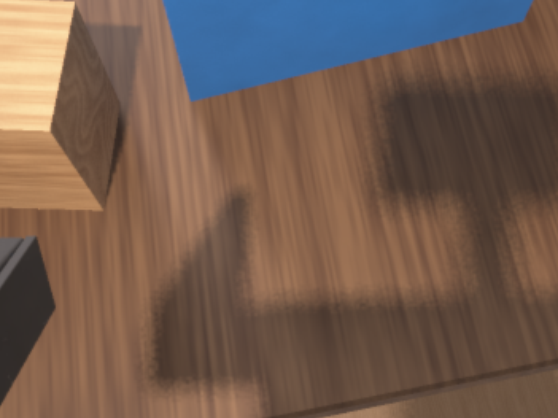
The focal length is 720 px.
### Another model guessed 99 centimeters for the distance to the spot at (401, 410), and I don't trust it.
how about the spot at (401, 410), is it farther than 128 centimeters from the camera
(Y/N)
N

